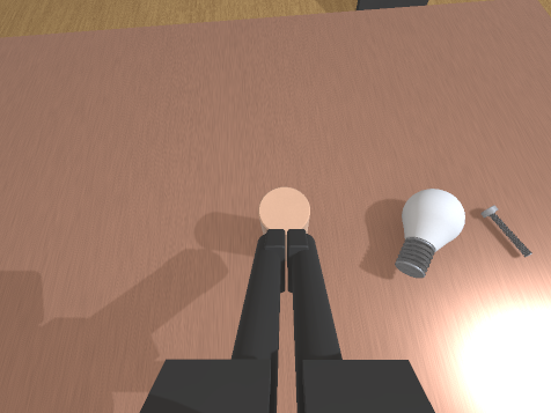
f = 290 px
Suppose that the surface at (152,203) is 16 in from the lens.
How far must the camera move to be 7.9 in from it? 8.1 in
